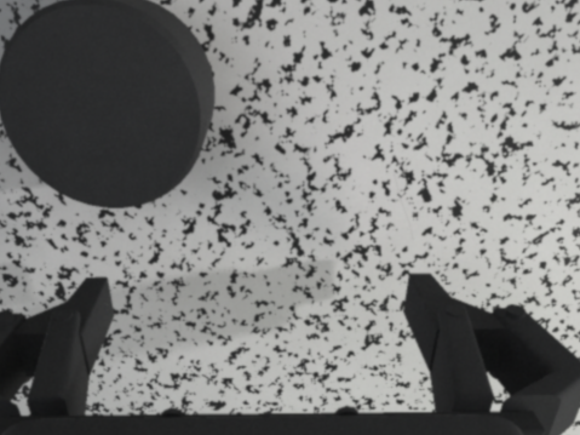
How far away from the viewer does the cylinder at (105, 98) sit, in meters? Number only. 0.118
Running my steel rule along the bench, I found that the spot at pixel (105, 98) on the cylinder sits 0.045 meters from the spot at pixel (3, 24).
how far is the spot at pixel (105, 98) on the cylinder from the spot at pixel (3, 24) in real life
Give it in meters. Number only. 0.045
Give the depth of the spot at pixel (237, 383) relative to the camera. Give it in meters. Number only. 0.191
